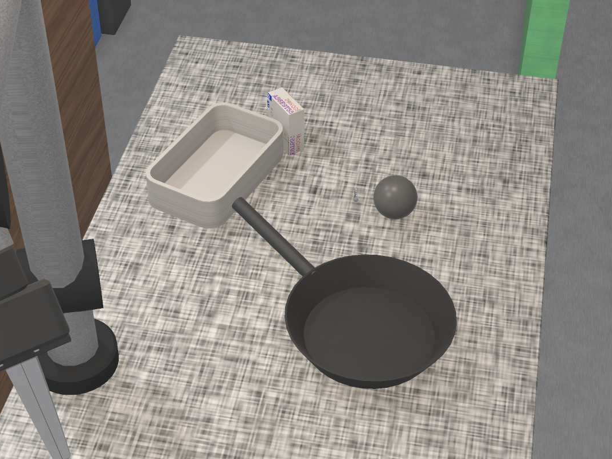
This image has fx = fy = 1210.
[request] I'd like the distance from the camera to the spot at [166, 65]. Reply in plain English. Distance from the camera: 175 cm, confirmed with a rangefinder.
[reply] Relative to the camera, the spot at [166, 65] sits at a depth of 175 cm.
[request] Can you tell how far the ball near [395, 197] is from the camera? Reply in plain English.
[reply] Along the camera's viewing axis, the ball near [395, 197] is 148 cm out.
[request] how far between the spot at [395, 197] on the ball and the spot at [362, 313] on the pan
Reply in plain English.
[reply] Measured in 3D, the distance from the spot at [395, 197] on the ball to the spot at [362, 313] on the pan is 17 cm.
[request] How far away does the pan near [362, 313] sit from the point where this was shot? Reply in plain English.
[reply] The depth of the pan near [362, 313] is 139 cm.
